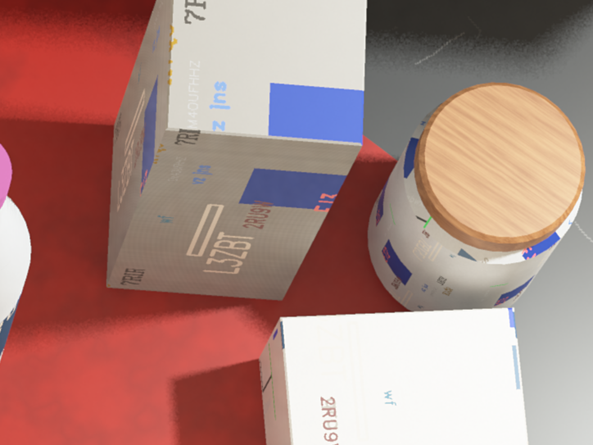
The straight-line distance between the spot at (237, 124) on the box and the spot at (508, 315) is 0.19 m.
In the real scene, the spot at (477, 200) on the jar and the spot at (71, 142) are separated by 0.19 m, point to point.
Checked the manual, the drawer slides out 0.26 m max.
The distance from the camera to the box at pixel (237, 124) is 1.54 m.
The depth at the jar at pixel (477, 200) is 1.64 m.
